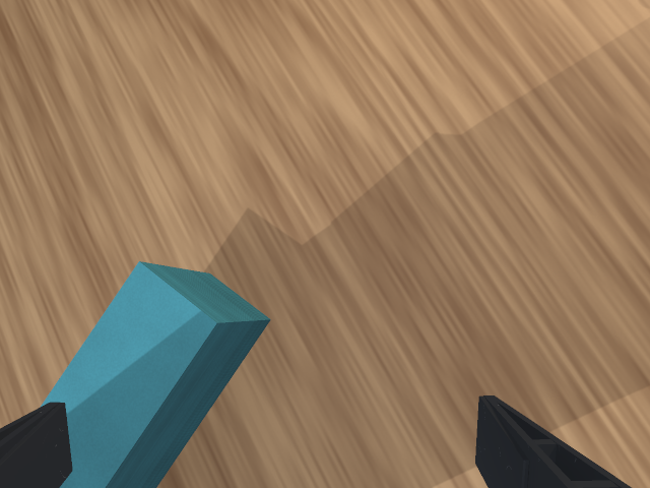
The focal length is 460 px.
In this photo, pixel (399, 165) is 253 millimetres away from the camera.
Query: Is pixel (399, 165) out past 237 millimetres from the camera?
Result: Yes.
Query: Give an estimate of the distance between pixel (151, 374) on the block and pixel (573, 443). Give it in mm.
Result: 194
